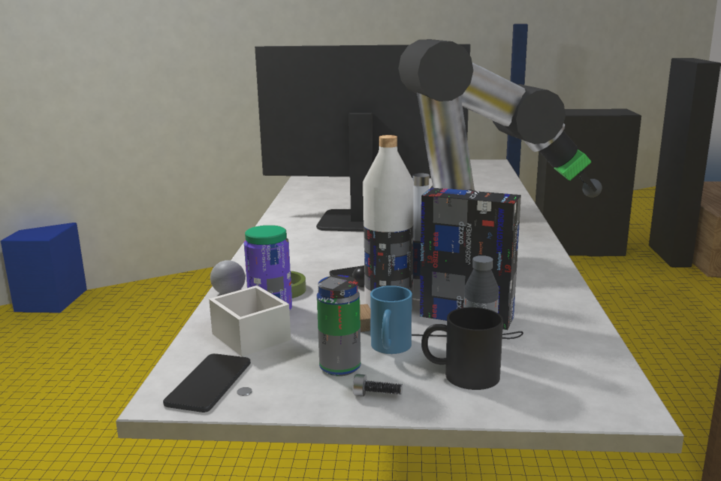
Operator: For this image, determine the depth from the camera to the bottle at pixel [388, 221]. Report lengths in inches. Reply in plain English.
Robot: Looks like 46.4 inches.
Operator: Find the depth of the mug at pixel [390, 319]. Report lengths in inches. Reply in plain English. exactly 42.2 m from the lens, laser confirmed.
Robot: It looks closer to 42.2 inches, so I'd double-check that 42.2 m.
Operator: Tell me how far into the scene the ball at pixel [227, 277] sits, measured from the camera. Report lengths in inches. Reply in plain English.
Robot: Somewhere near 50.9 inches.
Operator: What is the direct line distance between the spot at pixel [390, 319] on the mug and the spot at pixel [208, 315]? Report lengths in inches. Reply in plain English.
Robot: I get 14.3 inches.
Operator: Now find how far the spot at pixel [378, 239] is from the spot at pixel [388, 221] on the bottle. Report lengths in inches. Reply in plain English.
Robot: About 1.5 inches.
